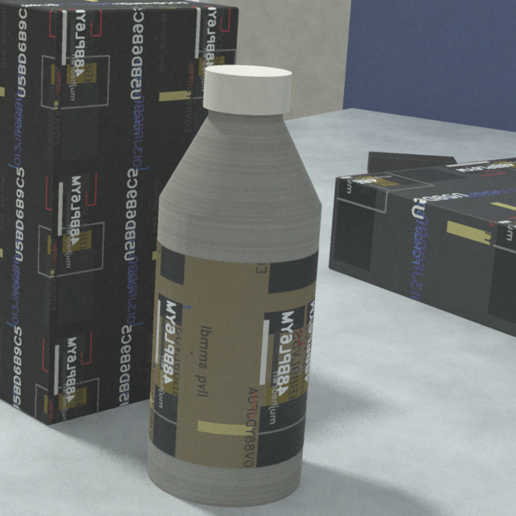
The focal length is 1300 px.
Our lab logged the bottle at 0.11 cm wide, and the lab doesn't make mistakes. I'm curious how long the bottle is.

15.5 cm

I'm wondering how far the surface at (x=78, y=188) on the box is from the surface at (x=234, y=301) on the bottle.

9.7 cm

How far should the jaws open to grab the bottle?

About 5.6 cm, going by the photo. Is 0.11 cm a typo?

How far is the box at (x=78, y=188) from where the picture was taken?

50.7 cm

